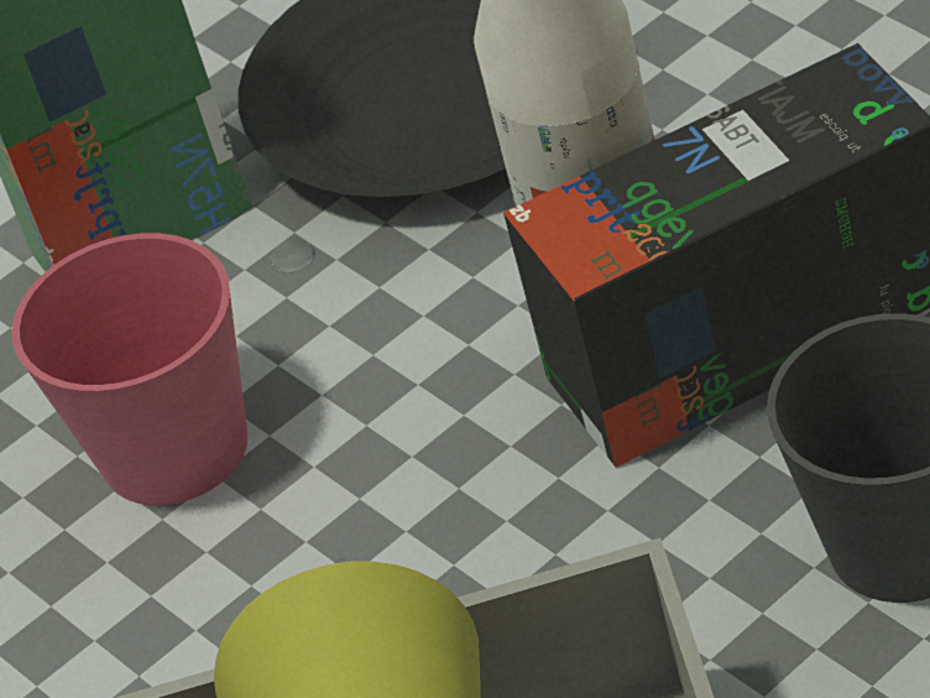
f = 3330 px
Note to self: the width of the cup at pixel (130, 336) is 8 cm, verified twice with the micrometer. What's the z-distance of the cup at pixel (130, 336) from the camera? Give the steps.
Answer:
True size = 8.0 cm (as stated)
Edges: (37, 383), (237, 358)
Size in the image = sqrt((237 - 37)**2 + (383 - 358)**2) = 202 px
Distance = focal length * true size / size in the image = 3330 * 8.0 / 202 = 131.9 cm
